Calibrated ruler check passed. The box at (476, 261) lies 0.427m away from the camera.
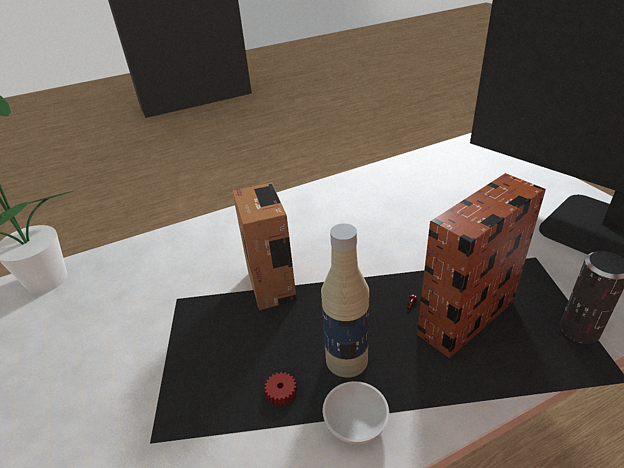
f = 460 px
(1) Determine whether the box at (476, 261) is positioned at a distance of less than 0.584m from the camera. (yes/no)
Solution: yes
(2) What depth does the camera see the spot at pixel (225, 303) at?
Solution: 0.587m
